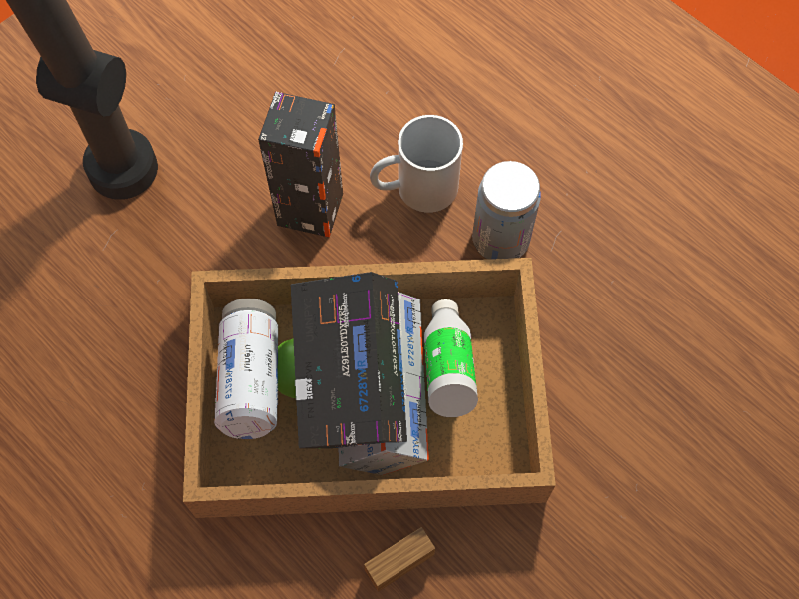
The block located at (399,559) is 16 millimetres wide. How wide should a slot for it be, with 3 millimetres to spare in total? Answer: 19 millimetres
